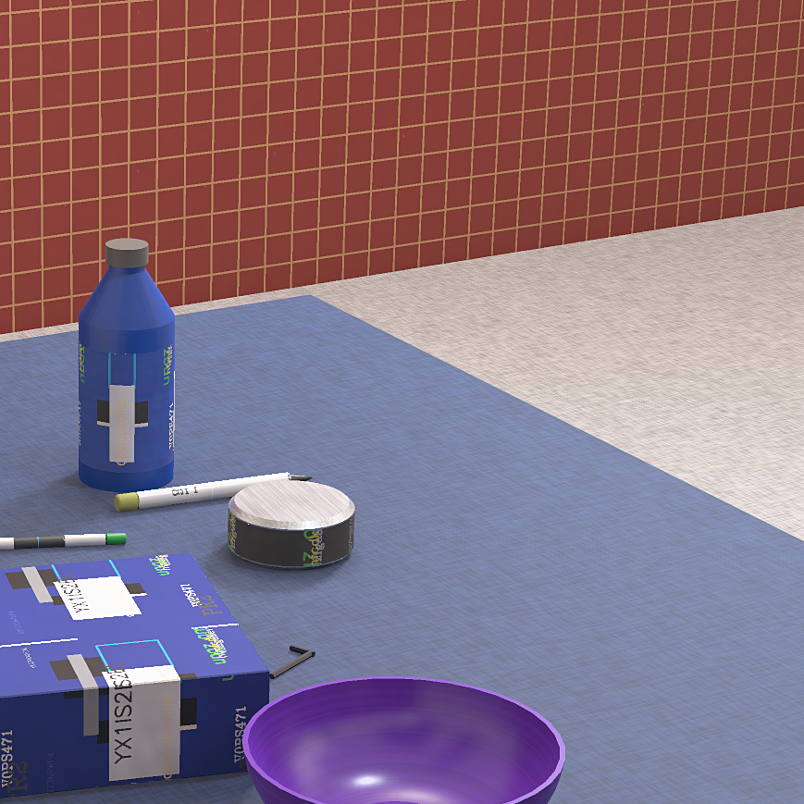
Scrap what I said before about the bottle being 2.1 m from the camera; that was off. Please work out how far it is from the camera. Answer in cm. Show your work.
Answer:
True size ~ 18.0 cm
Endpoints: (126, 238), (126, 492)
Apparent size = 492 - 238 = 254 px
Focal length ~ 2830 px
Depth = focal length * true size / apparent size = 2830 * 18.0 / 254 = 200.6 cm
